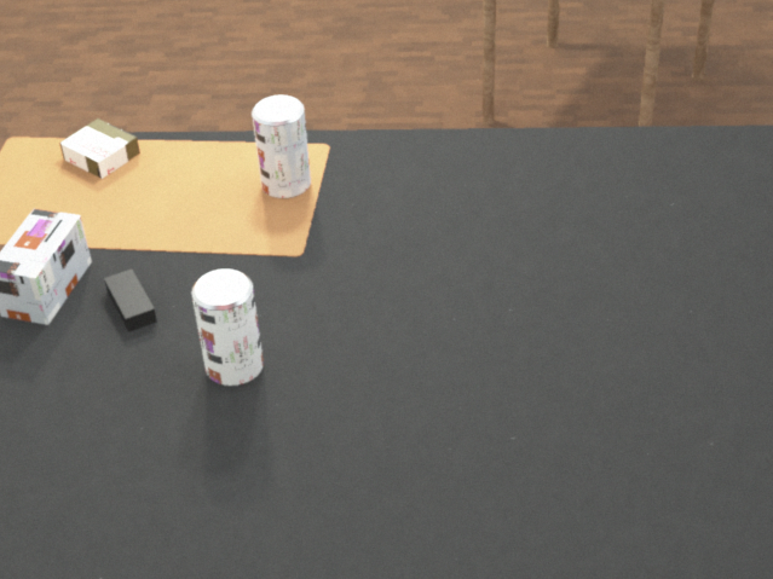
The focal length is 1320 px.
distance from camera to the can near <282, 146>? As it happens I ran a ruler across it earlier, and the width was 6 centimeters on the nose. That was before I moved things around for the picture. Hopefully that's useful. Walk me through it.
True size ≈ 6.0 cm (as stated)
Endpoints: (257, 149), (306, 144)
Apparent size = sqrt((306 - 257)^2 + (149 - 144)^2) = 49 px
Distance = focal length * true size / apparent size = 1320 * 6.0 / 49 = 161.6 cm
